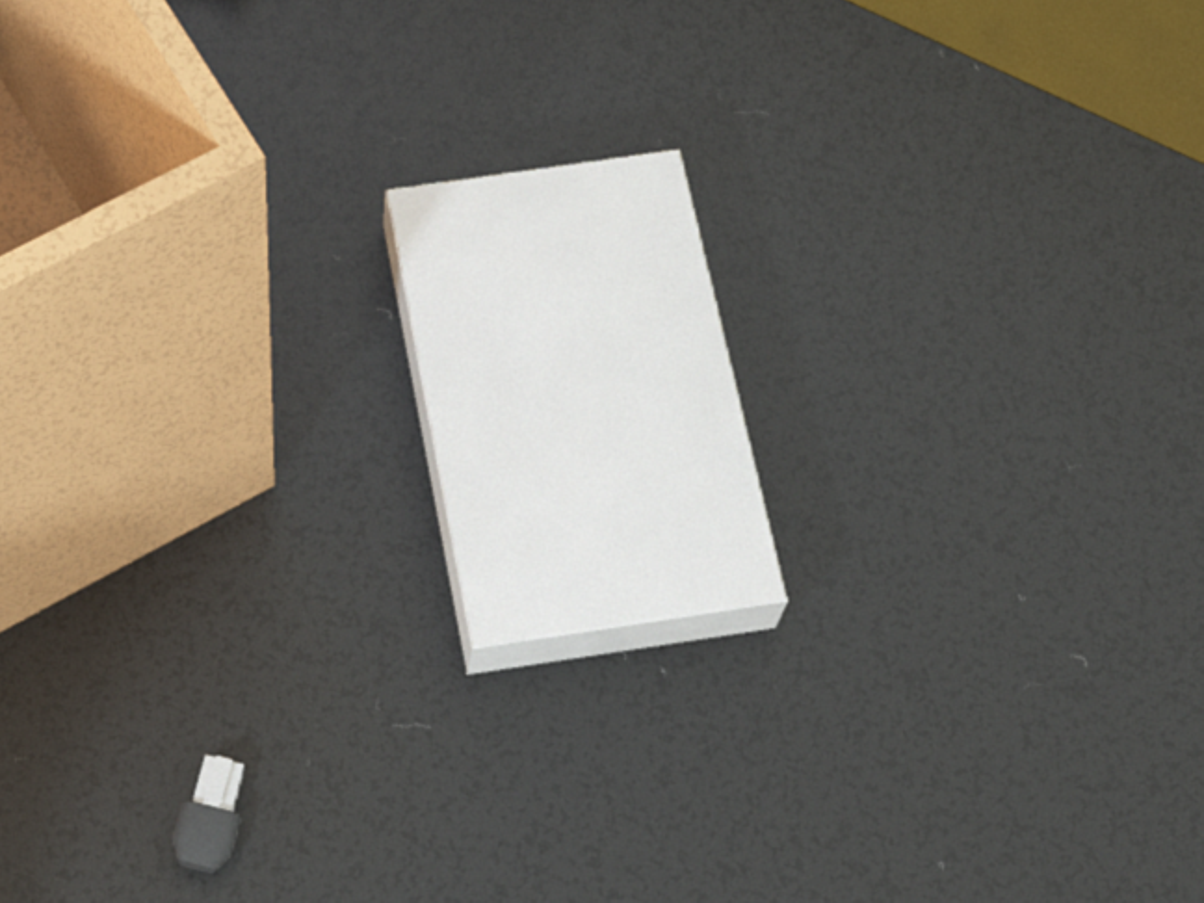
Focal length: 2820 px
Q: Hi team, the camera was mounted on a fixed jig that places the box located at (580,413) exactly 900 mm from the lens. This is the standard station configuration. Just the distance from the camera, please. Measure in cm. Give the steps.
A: Distance: about 90.0 cm (as stated)
No estimate is needed, so the answer is 90.0 cm.
